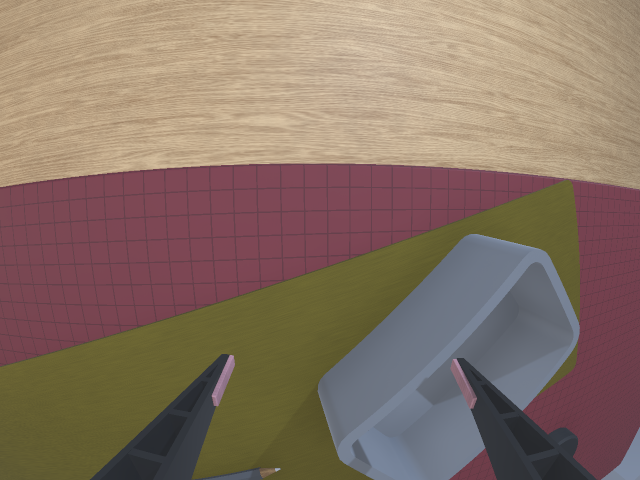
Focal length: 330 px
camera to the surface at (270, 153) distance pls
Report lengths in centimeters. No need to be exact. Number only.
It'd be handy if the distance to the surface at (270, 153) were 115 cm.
100
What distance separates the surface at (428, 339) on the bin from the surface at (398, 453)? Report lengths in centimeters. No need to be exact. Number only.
12
